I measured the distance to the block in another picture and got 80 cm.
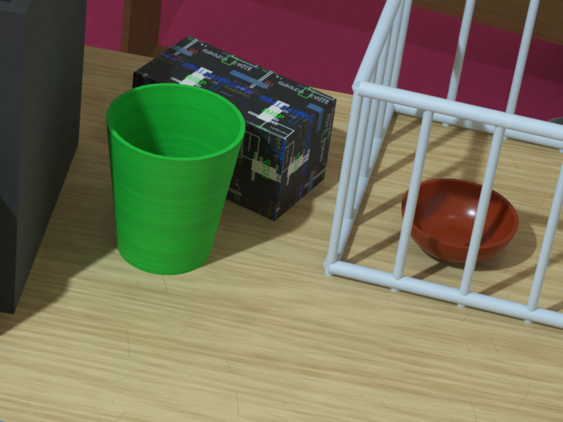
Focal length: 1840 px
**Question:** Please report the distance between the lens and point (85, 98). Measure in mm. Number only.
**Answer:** 1382

